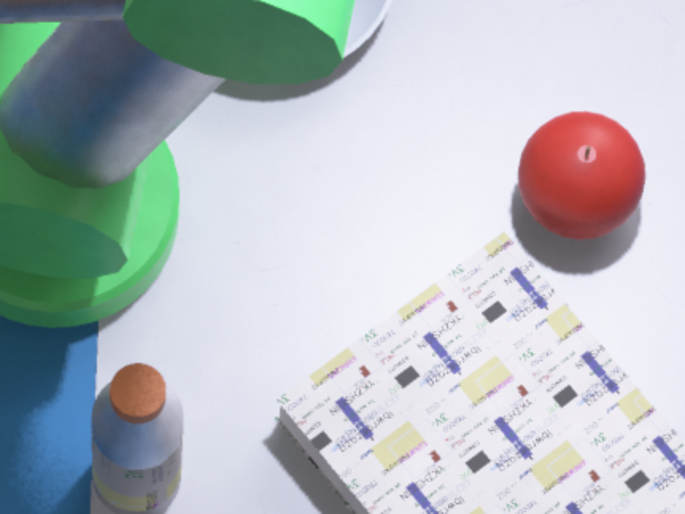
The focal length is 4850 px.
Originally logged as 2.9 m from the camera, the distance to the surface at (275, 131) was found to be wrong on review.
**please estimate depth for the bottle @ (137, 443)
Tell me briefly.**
Around 2.61 m.

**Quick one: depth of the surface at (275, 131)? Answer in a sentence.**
That's 2.8 m.

